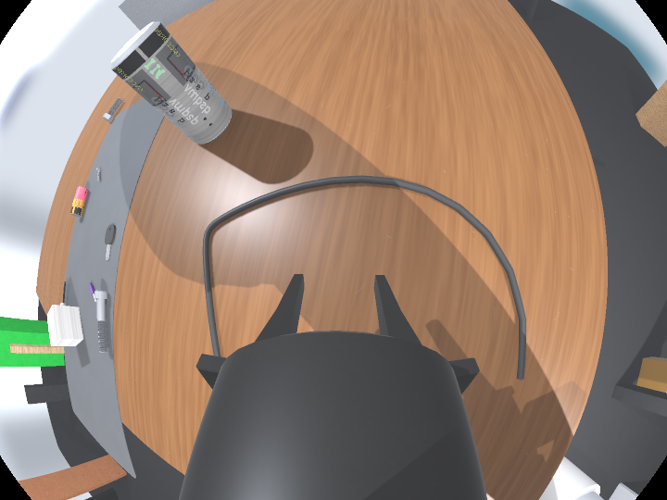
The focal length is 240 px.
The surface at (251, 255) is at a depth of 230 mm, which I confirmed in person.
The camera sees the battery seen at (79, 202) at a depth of 329 mm.
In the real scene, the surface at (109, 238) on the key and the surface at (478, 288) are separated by 515 mm, point to point.
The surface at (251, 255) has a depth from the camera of 230 mm.
